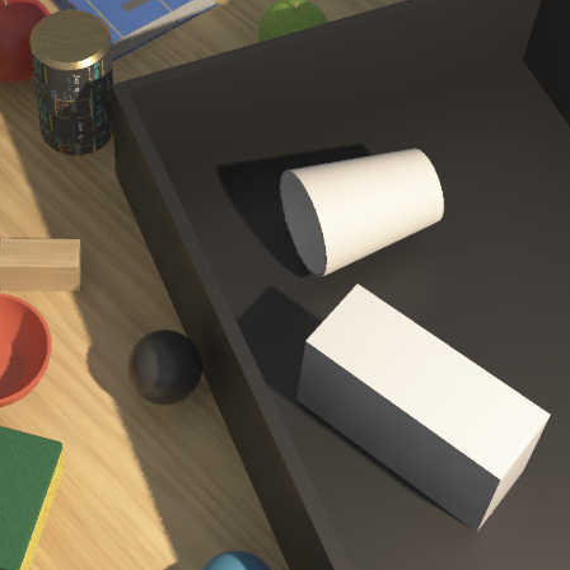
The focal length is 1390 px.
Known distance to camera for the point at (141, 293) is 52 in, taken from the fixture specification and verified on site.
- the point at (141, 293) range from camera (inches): 52
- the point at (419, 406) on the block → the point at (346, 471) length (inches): 5
